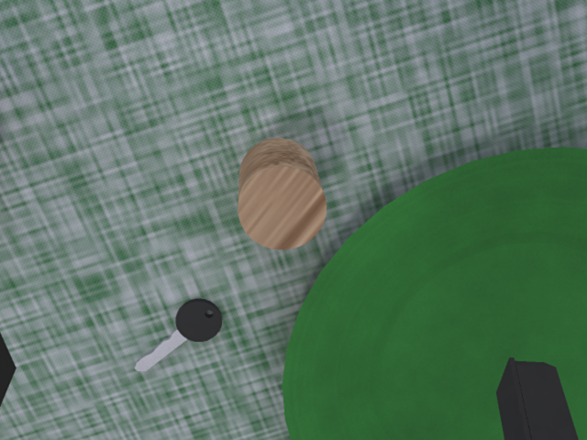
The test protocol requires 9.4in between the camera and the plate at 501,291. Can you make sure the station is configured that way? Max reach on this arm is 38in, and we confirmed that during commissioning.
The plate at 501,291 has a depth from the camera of 12.9in.
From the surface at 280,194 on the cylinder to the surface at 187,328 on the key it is 3.8in.
